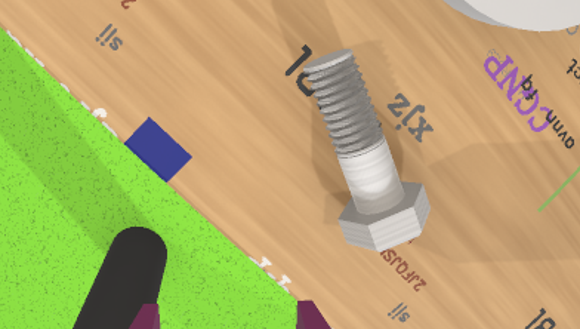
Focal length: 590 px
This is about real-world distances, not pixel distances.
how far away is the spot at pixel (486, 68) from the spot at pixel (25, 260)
About 839 mm.

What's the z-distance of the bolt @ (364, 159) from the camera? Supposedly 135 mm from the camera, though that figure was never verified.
About 211 mm.

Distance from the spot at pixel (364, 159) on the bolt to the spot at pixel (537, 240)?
About 106 mm.

